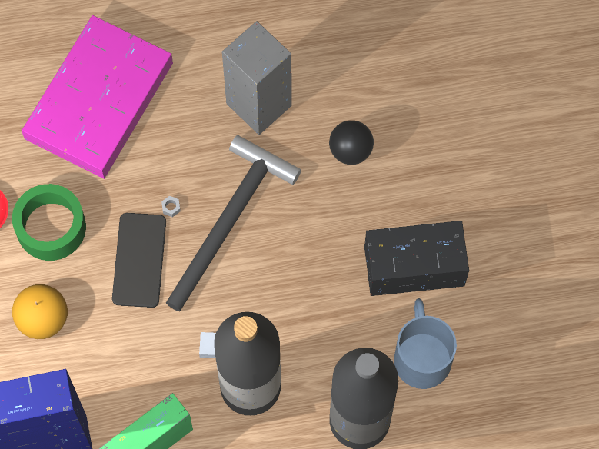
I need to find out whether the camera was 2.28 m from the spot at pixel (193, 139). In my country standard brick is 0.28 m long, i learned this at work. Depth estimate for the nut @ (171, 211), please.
2.91 m
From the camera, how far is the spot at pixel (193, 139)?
2.96 m
